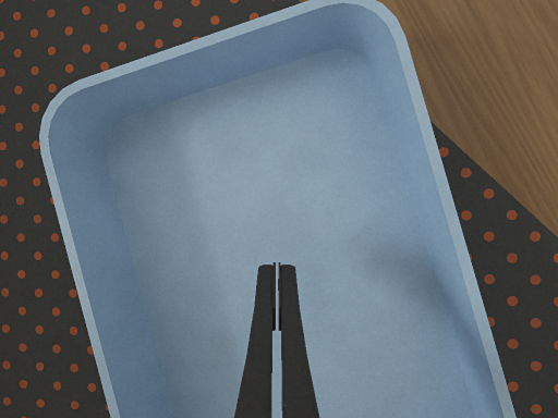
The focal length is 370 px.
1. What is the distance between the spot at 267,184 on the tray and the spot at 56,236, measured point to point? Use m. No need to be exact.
0.1 m.
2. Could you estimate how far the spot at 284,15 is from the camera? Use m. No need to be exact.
0.12 m.
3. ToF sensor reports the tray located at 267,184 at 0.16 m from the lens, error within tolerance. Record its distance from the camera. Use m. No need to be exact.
0.16 m.
